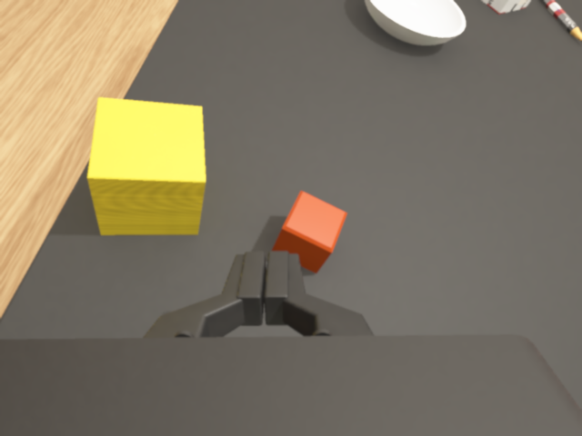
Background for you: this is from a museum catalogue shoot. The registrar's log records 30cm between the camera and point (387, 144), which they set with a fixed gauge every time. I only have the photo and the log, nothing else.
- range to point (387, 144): 30cm
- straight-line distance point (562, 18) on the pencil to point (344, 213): 49cm
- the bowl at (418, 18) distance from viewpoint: 41cm
